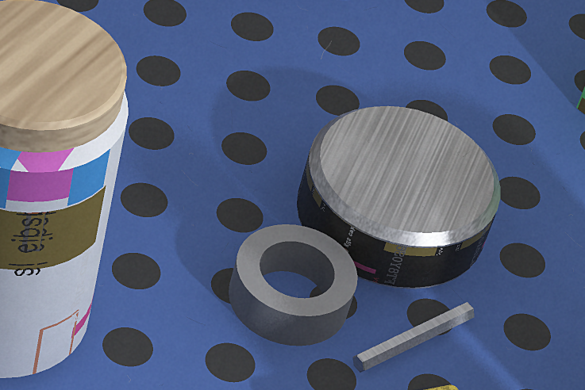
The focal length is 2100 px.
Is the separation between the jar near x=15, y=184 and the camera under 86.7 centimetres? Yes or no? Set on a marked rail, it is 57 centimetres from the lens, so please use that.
Yes
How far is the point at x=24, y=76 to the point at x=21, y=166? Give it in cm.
2.5 centimetres
